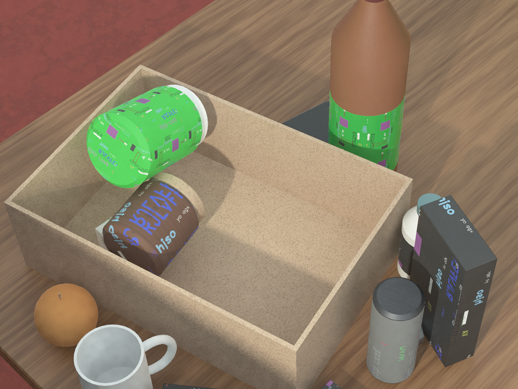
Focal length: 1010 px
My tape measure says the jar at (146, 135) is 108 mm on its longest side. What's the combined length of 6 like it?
648 mm.
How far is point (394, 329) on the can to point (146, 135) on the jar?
246 mm.
